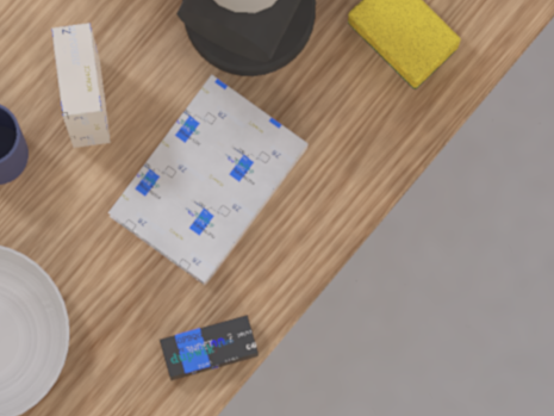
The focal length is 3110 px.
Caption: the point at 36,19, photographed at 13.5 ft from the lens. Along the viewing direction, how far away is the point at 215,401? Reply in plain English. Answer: The depth is 13.2 ft.
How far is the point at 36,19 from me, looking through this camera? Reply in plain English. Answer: 13.5 ft.
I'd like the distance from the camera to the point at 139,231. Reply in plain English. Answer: The depth is 13.2 ft.
